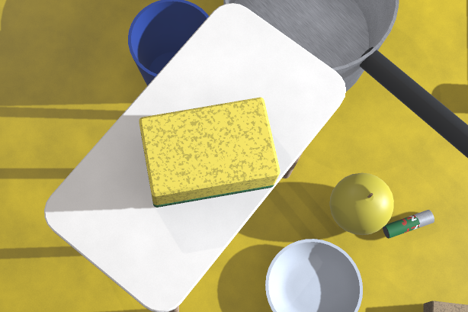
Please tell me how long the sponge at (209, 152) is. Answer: 9 cm
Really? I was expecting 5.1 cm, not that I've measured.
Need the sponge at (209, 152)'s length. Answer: 9 cm
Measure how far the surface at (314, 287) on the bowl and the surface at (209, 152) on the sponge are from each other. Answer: 27.4 cm
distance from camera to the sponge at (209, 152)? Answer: 48.6 cm
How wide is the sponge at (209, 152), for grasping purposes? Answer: 6.4 cm
